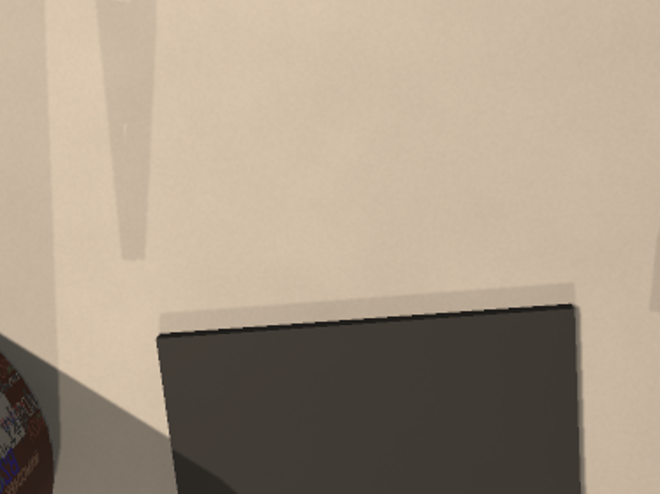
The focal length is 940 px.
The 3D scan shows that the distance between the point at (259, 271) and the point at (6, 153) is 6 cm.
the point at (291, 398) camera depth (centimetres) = 21
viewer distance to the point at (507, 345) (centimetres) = 20
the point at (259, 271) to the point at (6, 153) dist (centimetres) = 6
